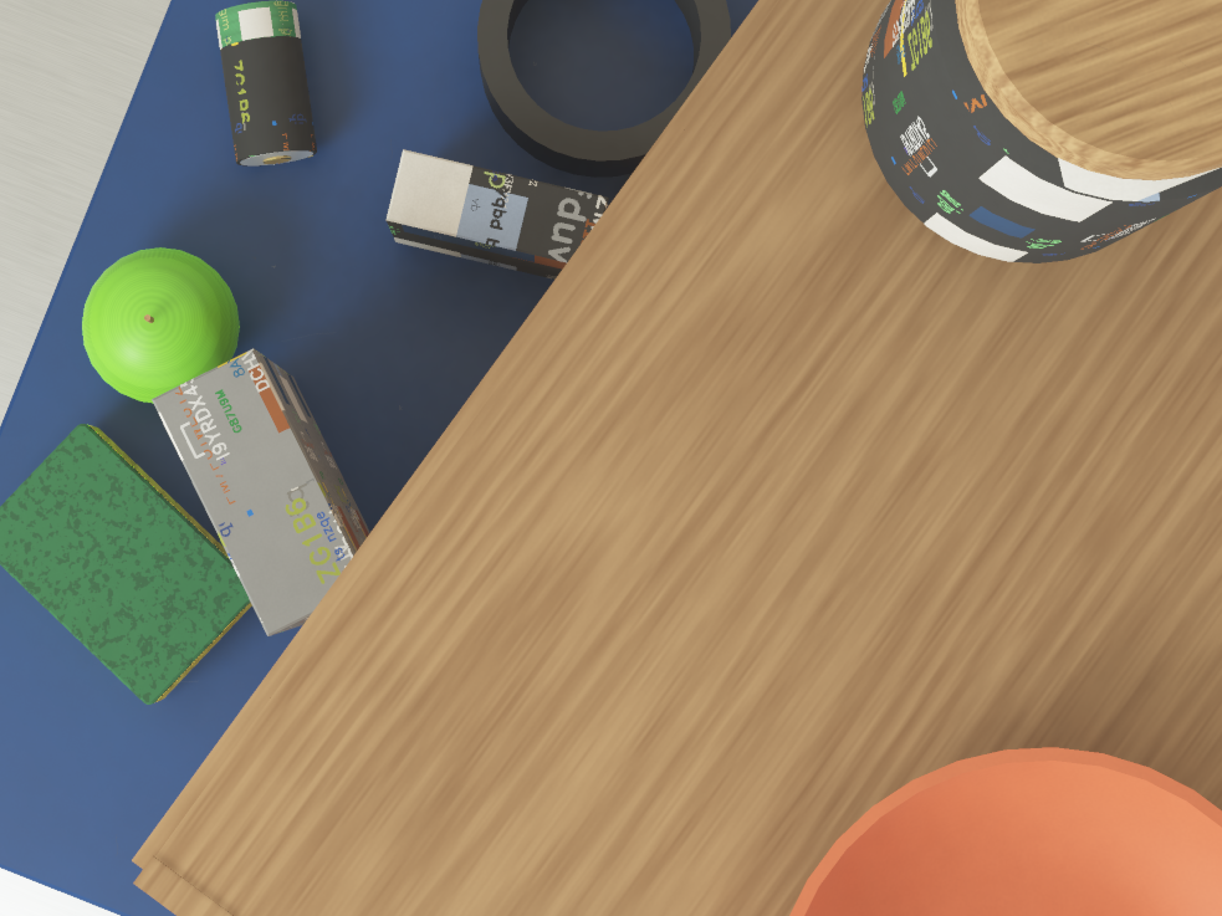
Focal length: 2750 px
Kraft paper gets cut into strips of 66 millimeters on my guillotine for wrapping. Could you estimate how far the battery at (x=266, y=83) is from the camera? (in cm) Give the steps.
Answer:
True size ≈ 6.4 cm
Edge pixels: (254, 3), (277, 163)
Apparent size = √((277 − 254)² + (163 − 3)²) = 162 px
Depth = focal length × true size / apparent size = 2750 × 6.4 / 162 = 108.6 cm
